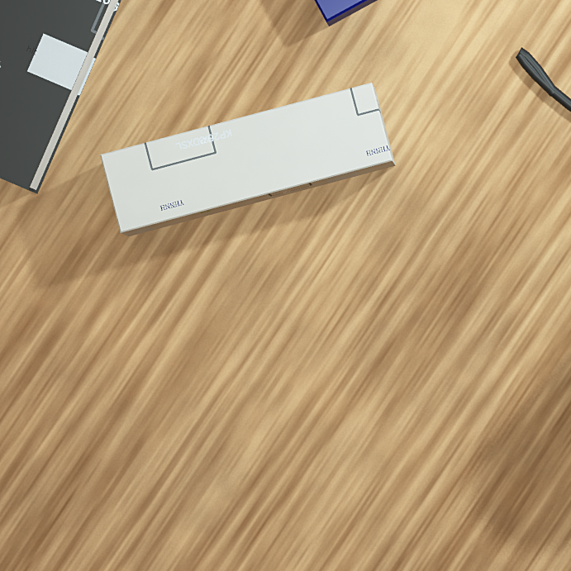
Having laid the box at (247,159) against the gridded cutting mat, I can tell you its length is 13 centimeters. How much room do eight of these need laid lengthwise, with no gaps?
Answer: 104 centimeters
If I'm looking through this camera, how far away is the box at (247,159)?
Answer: 140 centimeters
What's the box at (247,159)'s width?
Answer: 4 centimeters
